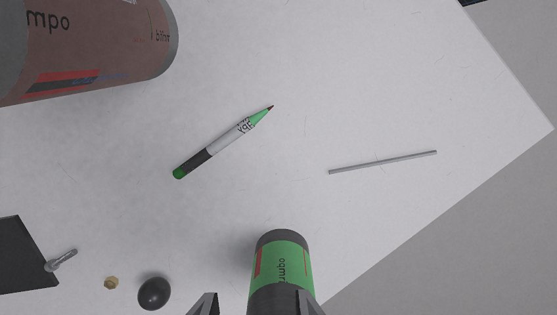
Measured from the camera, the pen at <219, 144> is 7.3 inches away.
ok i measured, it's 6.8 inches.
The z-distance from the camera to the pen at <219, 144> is 6.8 inches.
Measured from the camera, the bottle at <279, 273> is 6.3 inches away.
